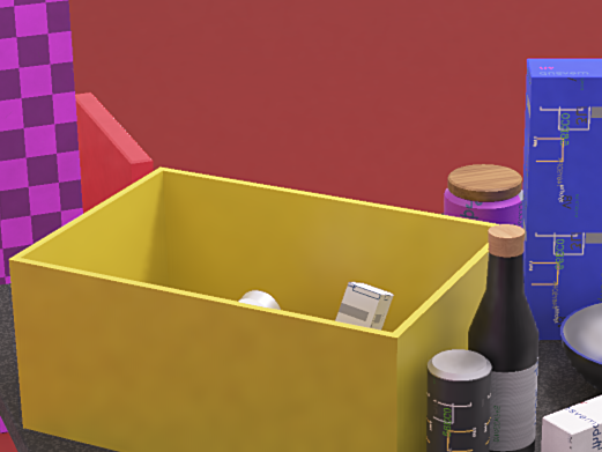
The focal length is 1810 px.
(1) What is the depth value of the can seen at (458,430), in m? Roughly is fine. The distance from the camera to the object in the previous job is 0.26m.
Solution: 1.5
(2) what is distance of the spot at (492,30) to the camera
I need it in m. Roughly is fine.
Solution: 5.5
